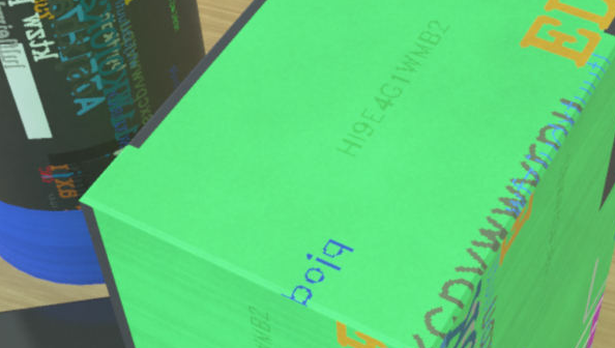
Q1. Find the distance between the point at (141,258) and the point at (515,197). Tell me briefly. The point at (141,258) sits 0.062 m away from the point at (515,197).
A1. 0.062 m

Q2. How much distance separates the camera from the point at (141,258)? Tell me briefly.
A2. 0.207 m.

